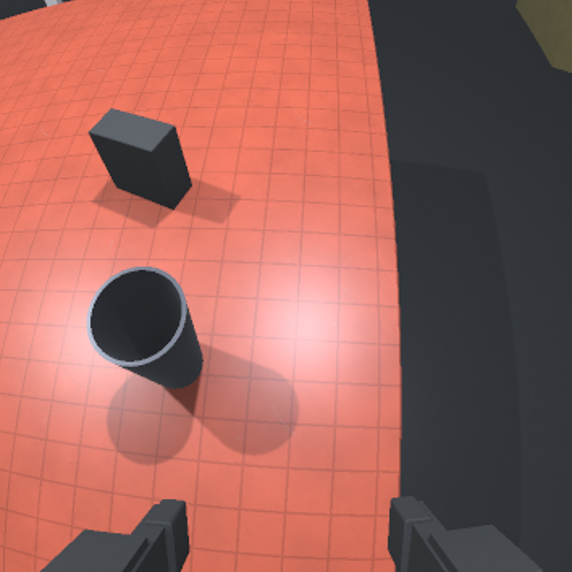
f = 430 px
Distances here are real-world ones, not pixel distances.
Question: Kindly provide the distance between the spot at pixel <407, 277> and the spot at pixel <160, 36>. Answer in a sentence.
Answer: The vector from the spot at pixel <407, 277> to the spot at pixel <160, 36> has a length of 94.6 cm.

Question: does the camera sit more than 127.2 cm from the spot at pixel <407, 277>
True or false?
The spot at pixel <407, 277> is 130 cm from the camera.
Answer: true

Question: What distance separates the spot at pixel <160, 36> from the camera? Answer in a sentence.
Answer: The spot at pixel <160, 36> is at a depth of 61.9 cm.

